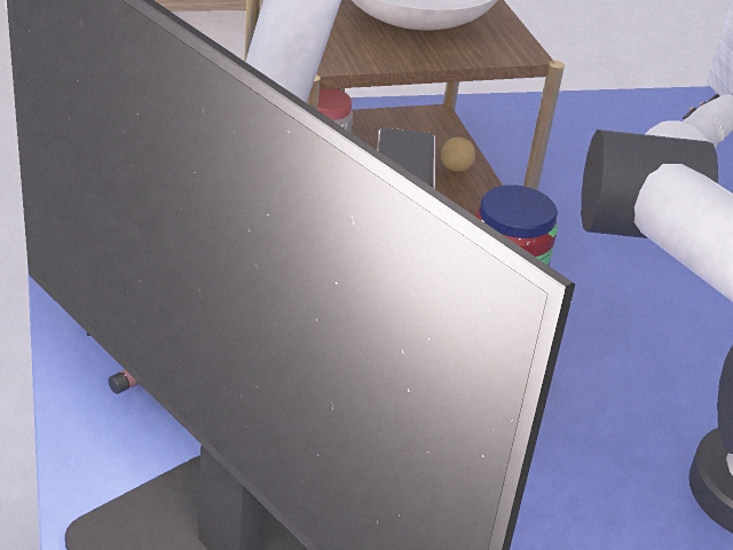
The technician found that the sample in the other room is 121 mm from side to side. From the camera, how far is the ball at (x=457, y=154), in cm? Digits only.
153.7
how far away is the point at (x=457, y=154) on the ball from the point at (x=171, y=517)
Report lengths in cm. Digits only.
63.9
